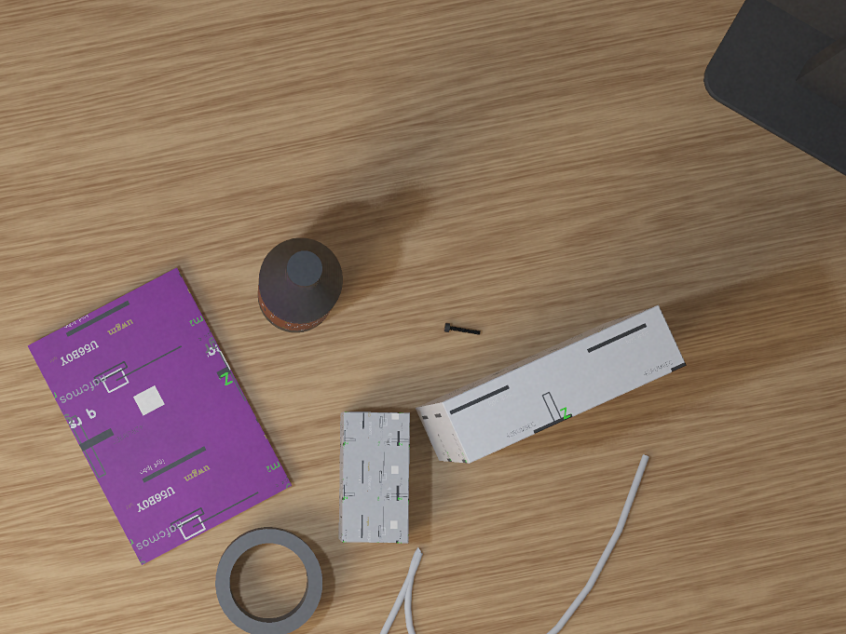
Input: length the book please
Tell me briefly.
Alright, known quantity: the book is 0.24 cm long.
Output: Roughly 0.24 m. The 0.24 cm figure must have the wrong number or unit.
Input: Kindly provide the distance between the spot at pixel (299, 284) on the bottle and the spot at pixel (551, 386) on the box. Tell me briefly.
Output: About 0.23 m apart.
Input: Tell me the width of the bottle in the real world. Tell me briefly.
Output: Looks like 0.08 m.
